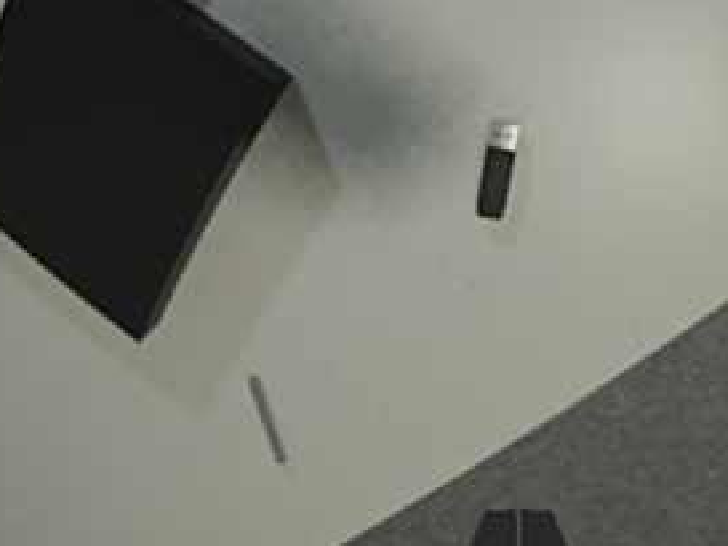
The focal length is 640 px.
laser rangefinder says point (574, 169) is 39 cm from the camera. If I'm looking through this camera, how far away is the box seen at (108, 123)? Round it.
42 cm.
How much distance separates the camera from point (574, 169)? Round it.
39 cm.
